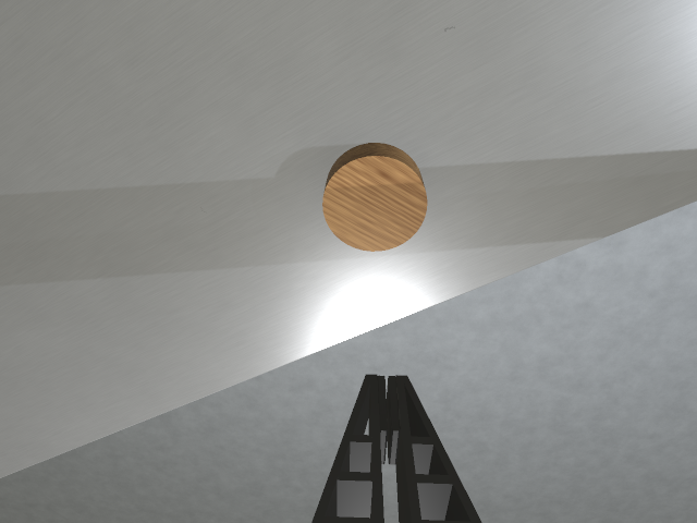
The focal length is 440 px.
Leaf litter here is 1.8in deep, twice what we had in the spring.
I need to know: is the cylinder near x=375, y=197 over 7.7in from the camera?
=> Yes
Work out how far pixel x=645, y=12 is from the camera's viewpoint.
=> Around 8.5in
